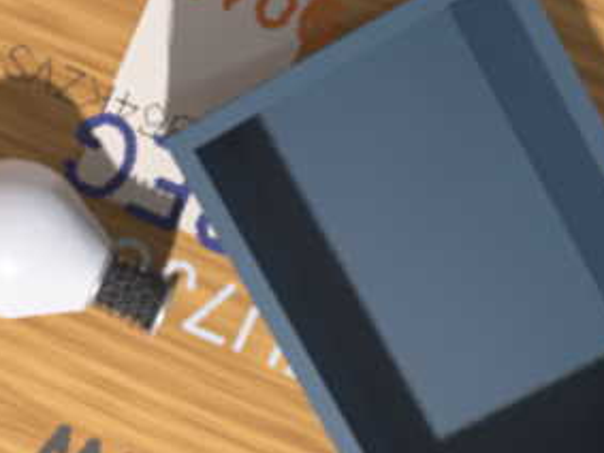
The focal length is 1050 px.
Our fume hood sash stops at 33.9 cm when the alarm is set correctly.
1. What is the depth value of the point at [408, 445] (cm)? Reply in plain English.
Roughly 21.6 cm.
